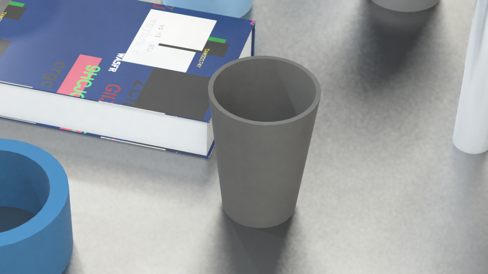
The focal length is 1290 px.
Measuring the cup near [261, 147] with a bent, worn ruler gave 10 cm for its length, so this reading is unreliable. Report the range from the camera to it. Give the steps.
True size ~ 10.8 cm
Endpoints: (260, 55), (281, 223)
Size in the image = sqrt((281 - 260)**2 + (223 - 55)**2) = 169 px
Distance from the camera = focal length * true size / size in the image = 1290 * 10.8 / 169 = 82.4 cm
